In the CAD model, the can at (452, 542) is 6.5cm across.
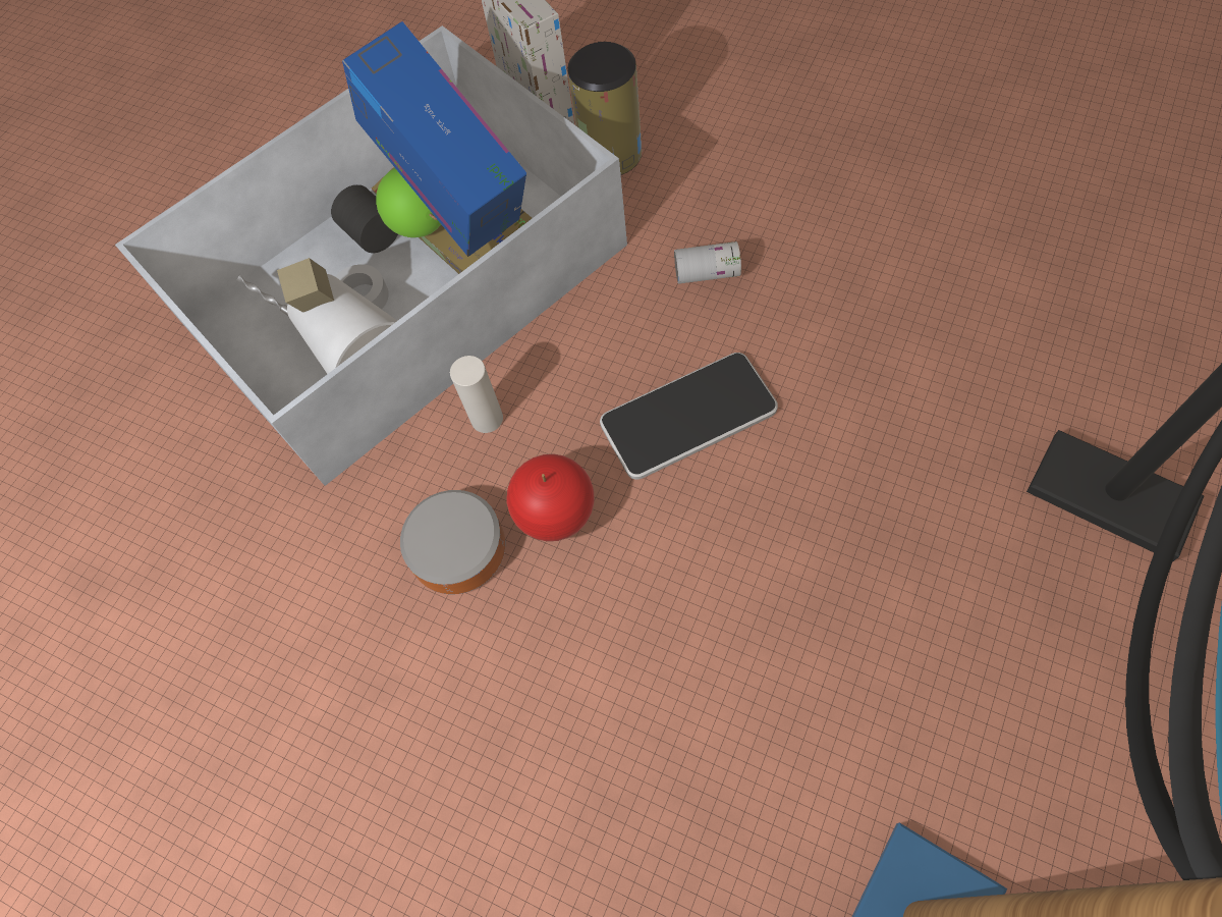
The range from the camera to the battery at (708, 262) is 69.8cm.
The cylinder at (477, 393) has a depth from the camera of 62.6cm.
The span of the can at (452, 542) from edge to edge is 6.5cm.
